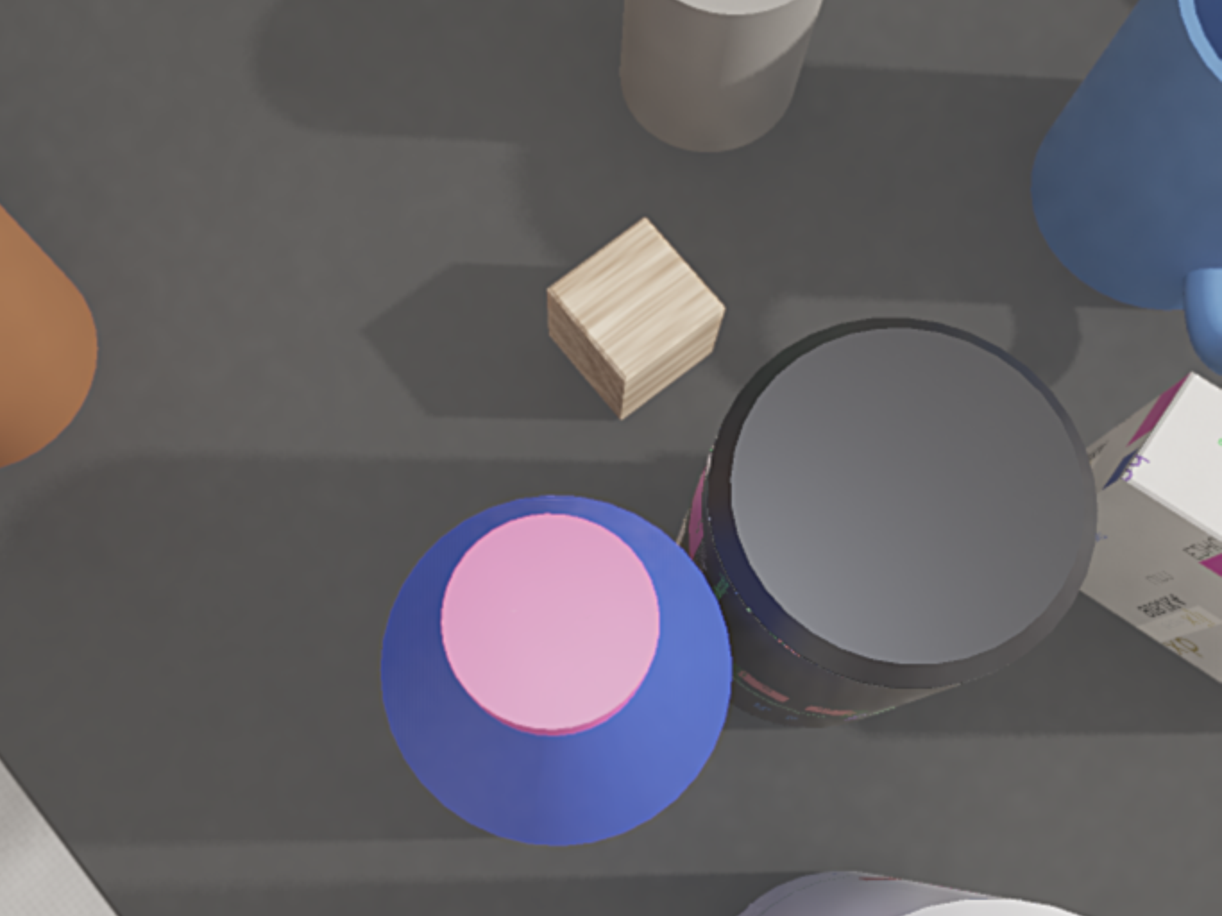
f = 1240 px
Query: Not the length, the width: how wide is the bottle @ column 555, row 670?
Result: 61 mm
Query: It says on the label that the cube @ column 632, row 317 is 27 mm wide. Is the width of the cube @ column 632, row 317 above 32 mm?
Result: no
